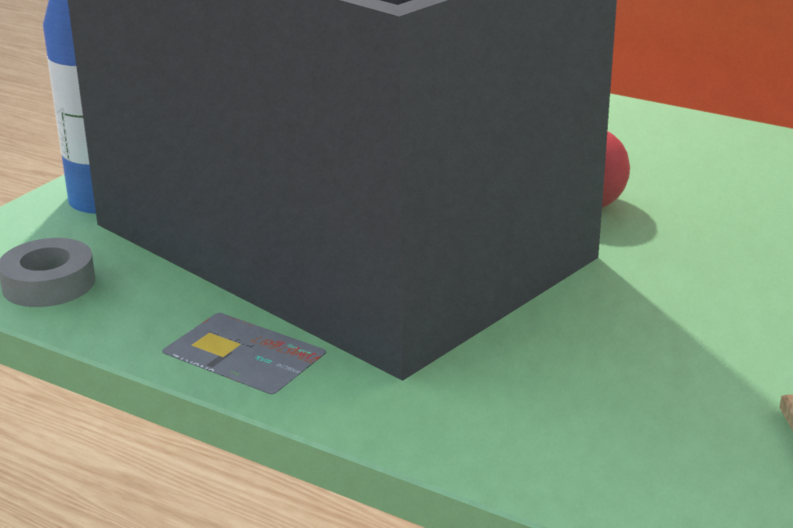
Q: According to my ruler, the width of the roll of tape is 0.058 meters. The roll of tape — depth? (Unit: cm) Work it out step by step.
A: Real size ≈ 5.8 cm (from the question)
Endpoints: (0, 280), (92, 264)
Size in the image = √((92 - 0)² + (280 - 264)²) = 93 px
Focal length ≈ 1240 px
Distance from the camera = focal length · real size / size in the image = 1240 · 5.8 / 93 = 77.3 cm
